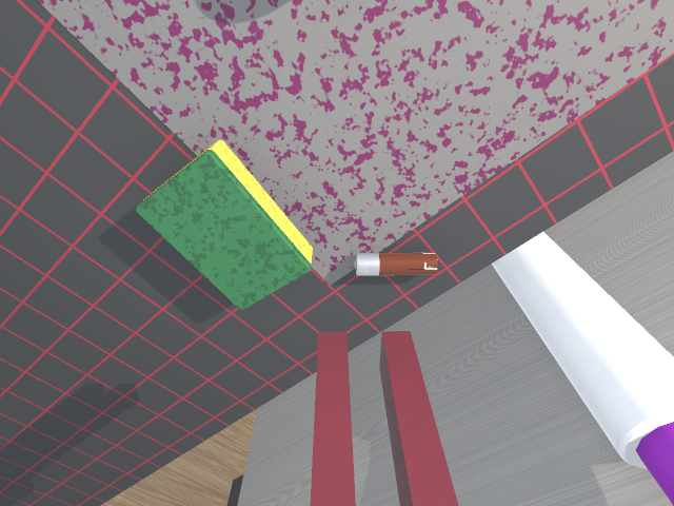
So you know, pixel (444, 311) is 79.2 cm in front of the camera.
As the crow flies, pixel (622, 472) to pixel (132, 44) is 61.5 cm.
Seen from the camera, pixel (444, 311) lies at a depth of 79.2 cm.
